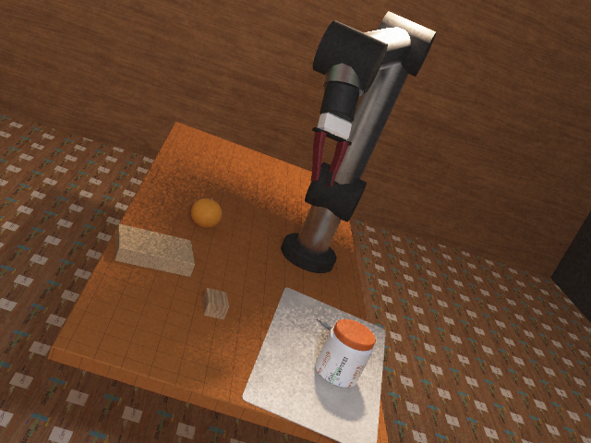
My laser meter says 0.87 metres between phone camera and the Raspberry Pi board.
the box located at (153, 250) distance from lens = 1.51 metres
